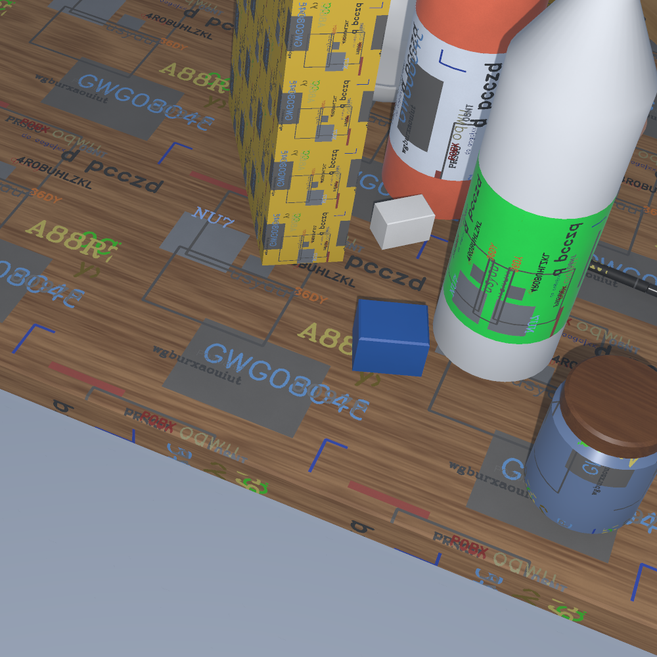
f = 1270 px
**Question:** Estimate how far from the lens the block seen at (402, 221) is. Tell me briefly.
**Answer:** Depth: 924 millimetres.

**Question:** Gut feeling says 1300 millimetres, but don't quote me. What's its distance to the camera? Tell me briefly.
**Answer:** About 924 millimetres from the camera.

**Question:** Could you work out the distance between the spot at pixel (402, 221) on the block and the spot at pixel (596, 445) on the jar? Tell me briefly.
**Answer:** About 260 millimetres, straight-line.

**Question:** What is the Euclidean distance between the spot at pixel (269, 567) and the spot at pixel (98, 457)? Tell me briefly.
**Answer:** Roughly 283 millimetres.

